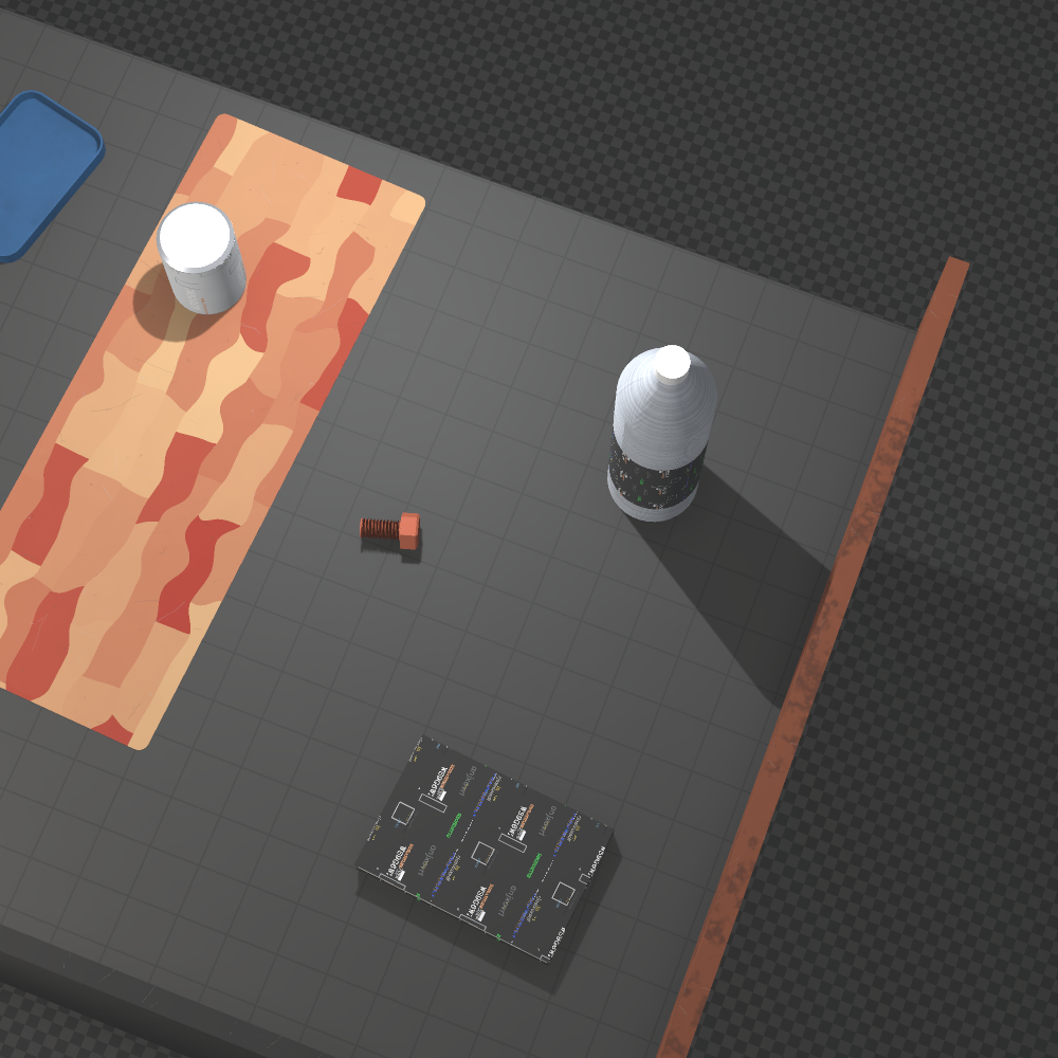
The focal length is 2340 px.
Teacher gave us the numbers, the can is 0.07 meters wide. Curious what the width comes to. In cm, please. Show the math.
Physical size: about 7.0 cm, as given
So the width is 7.0 cm.
